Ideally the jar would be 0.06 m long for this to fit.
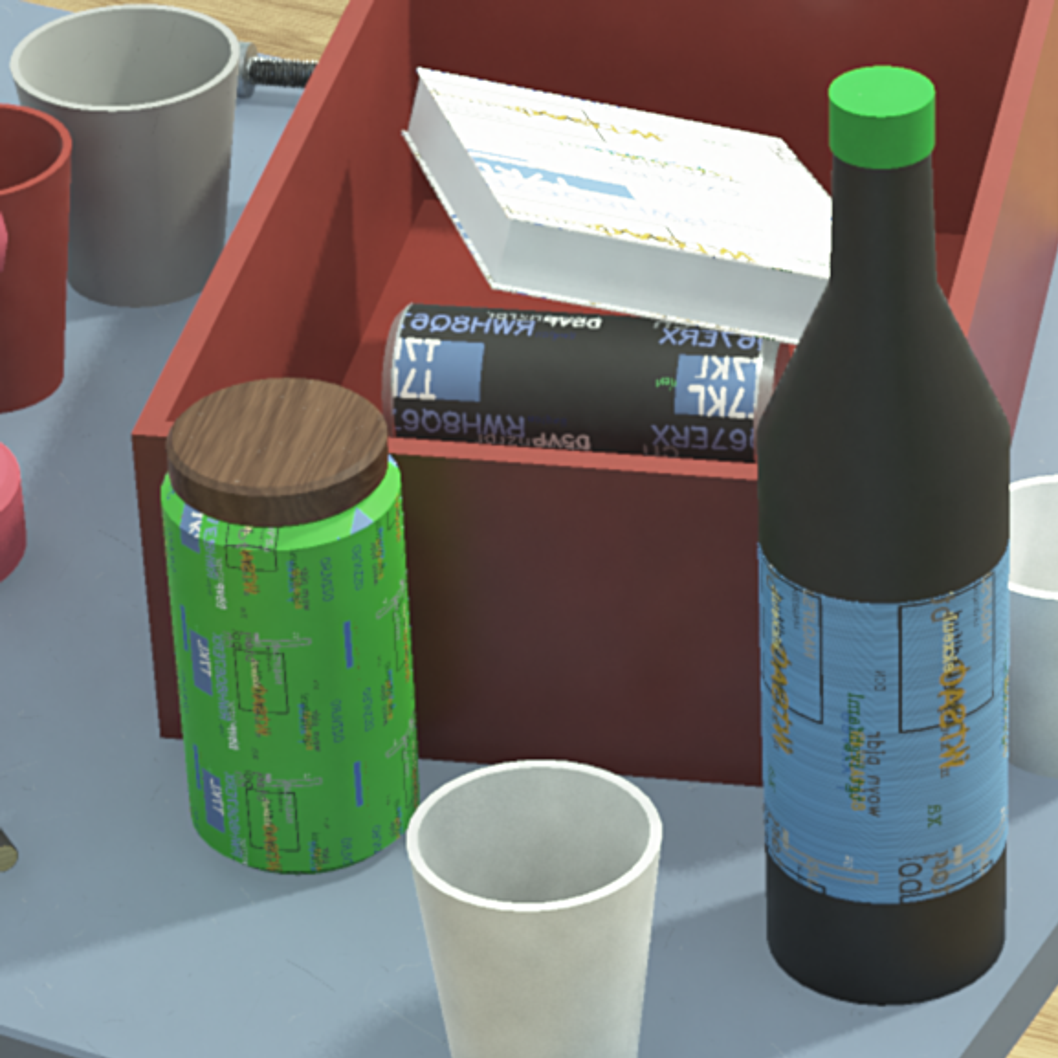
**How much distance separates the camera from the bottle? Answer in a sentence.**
That's 1.56 m.

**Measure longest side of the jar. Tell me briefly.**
0.16 m or so.

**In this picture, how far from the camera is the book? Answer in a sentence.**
It's 1.8 m away.

